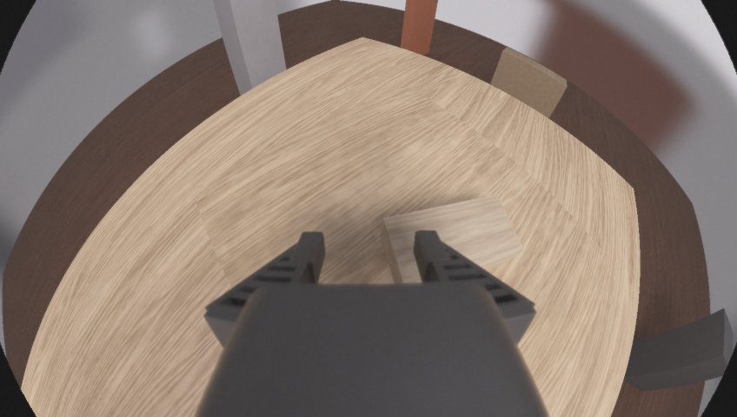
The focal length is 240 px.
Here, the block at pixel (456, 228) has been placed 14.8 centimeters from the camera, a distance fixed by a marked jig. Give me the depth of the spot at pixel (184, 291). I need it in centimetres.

13.9 cm

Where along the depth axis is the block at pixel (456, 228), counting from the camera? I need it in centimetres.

14.8 cm

